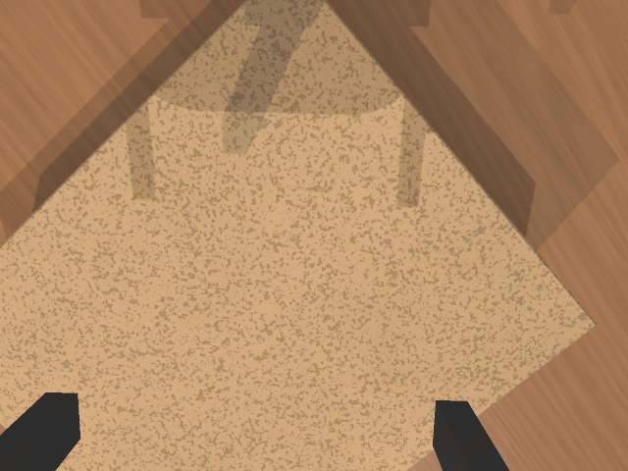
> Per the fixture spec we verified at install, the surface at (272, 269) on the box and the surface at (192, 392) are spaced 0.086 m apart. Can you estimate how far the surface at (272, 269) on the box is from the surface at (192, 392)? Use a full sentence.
Measured point to point, the surface at (272, 269) on the box and the surface at (192, 392) are 0.086 m apart.
